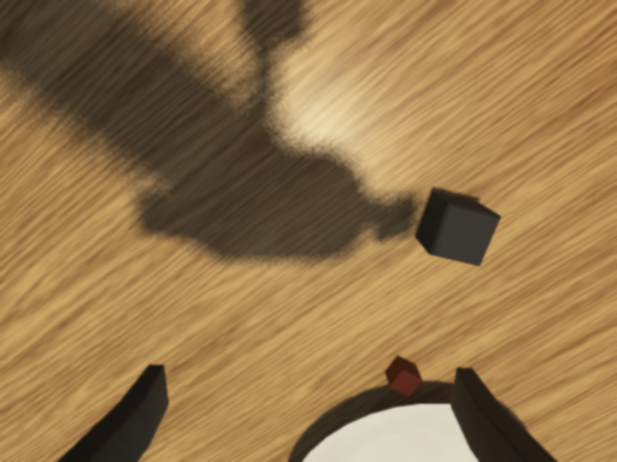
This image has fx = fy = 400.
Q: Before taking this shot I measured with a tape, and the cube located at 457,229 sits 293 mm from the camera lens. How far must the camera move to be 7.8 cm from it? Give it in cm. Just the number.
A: 21.5
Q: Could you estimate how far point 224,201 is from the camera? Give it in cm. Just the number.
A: 32.5
